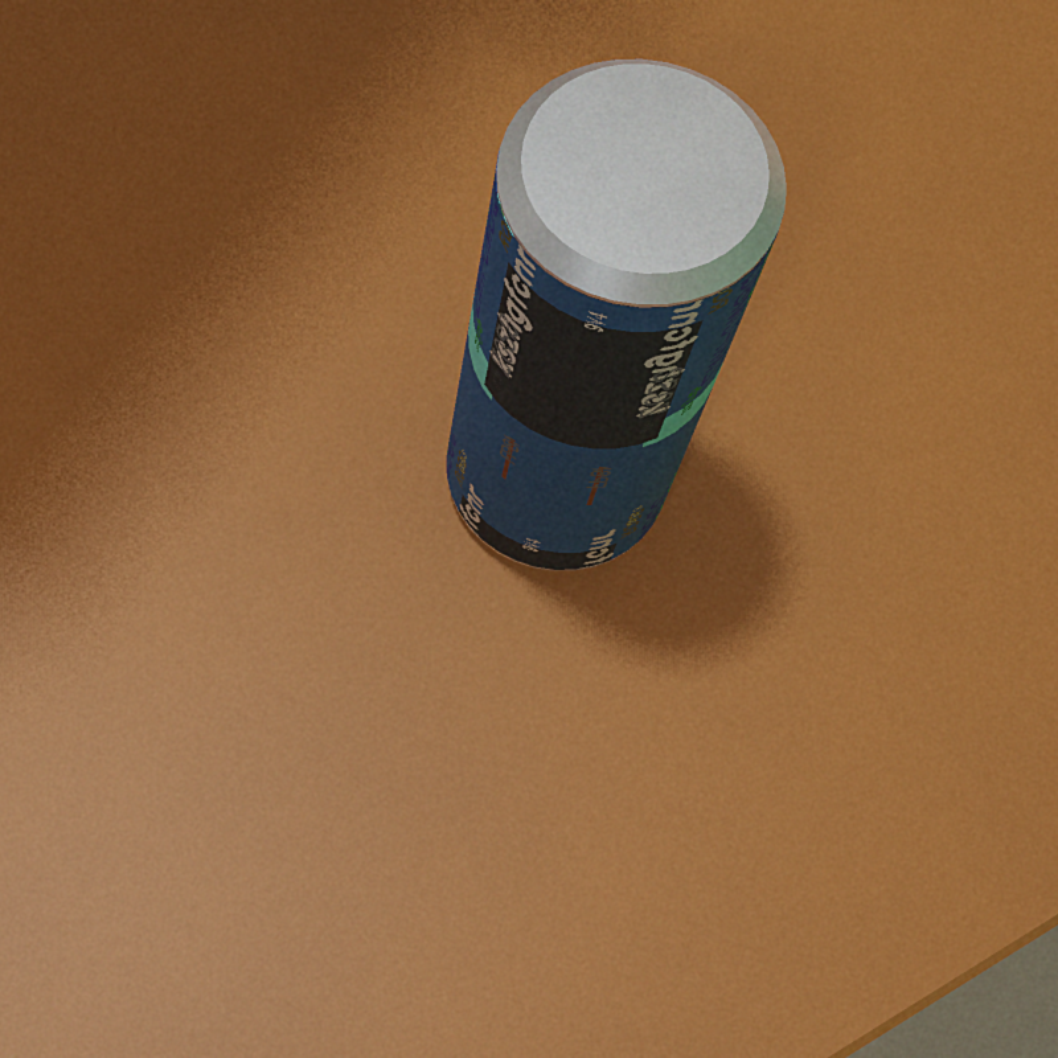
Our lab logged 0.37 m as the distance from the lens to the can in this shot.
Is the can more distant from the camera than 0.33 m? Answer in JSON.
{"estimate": true}
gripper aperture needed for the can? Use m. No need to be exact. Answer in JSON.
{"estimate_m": 0.05}
